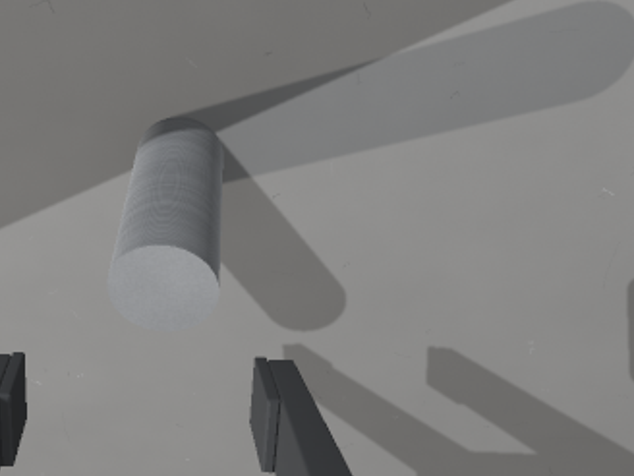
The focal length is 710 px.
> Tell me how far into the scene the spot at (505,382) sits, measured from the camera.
30.4 cm
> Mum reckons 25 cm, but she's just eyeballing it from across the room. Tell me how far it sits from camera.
30.4 cm
